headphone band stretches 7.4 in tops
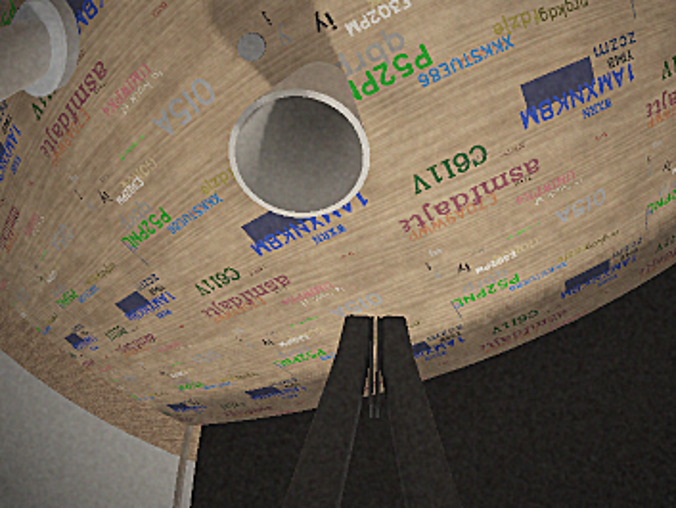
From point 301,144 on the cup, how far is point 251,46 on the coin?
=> 3.2 in
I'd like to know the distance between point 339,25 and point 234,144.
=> 4.9 in
